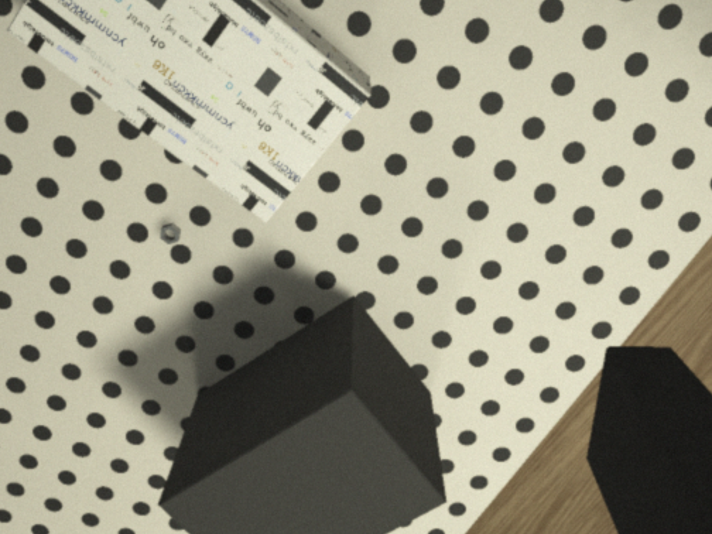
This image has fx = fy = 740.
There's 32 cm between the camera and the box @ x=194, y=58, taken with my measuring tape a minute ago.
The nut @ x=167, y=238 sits 40 cm from the camera.
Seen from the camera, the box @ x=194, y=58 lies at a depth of 32 cm.
